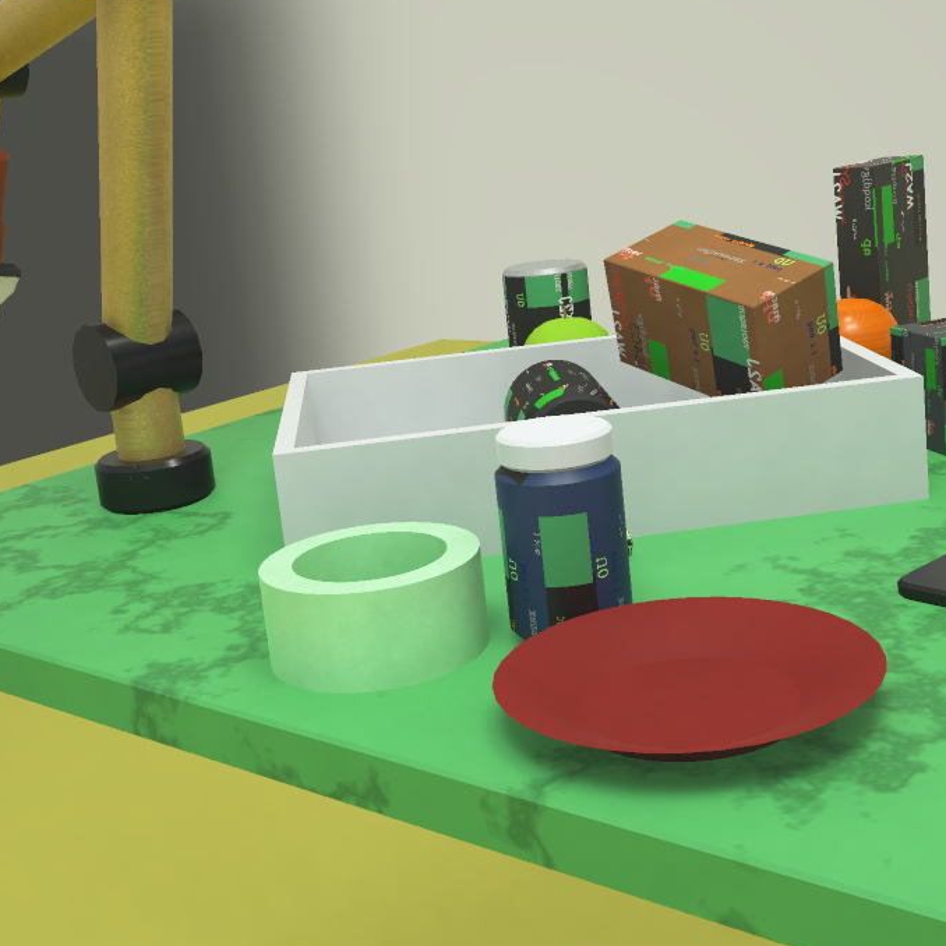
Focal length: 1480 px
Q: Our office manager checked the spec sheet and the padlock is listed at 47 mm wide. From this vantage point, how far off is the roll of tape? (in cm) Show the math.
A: True span ≈ 10.5 cm
Endpoints: (265, 623), (485, 592)
Span in the image = sqrt((485 - 265)^2 + (623 - 592)^2) = 222 px
Depth = focal length * true span / span in the image = 1480 * 10.5 / 222 = 70.0 cm
